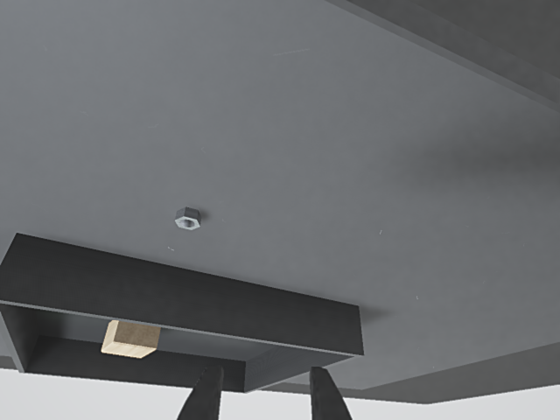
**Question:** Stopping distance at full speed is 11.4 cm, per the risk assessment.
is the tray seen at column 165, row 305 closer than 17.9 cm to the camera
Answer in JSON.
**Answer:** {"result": false}

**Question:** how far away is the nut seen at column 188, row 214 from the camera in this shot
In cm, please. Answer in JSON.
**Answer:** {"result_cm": 20.5}

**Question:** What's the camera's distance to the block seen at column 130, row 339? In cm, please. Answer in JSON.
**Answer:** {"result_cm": 34.2}

